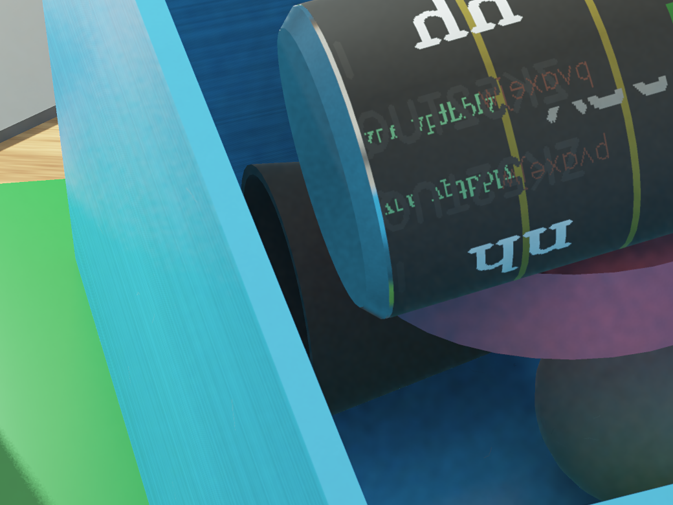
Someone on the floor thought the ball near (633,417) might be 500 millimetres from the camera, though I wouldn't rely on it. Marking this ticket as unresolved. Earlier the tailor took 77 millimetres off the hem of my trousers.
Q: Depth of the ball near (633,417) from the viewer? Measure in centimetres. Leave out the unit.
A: 51
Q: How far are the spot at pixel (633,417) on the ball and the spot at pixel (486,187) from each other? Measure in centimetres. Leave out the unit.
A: 13
